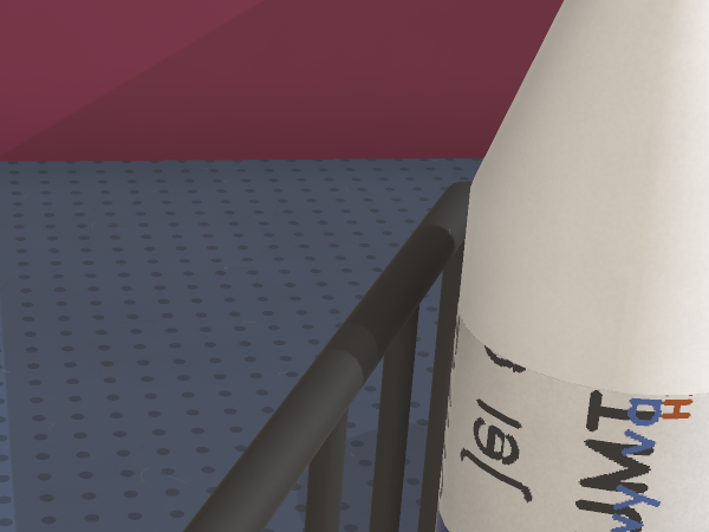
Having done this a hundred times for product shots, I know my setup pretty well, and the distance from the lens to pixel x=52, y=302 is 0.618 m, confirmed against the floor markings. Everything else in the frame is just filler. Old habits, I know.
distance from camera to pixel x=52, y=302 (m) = 0.618
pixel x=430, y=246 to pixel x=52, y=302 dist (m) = 0.279
